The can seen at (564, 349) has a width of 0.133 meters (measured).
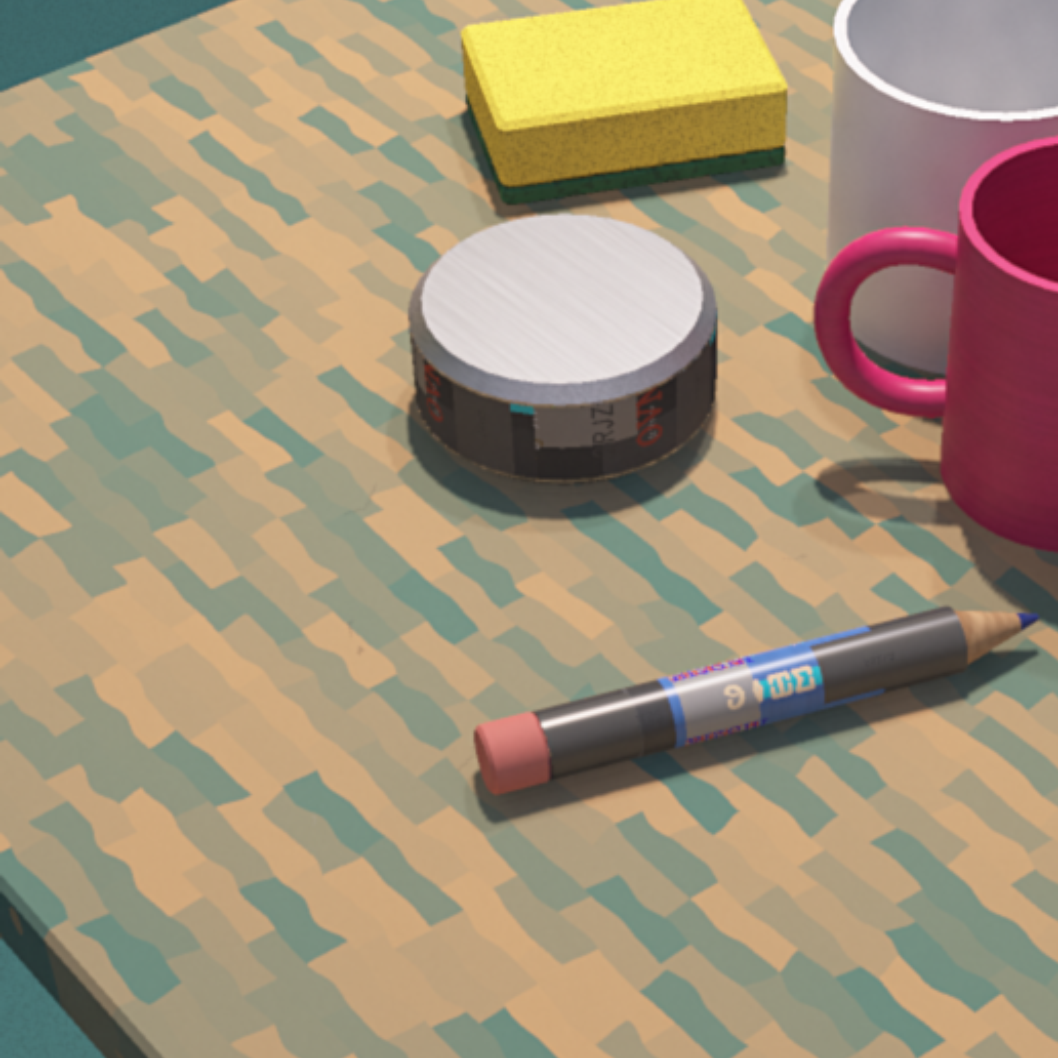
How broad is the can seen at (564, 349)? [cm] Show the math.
Actual size: about 13.3 cm (as stated)
So the width is 13.3 cm.
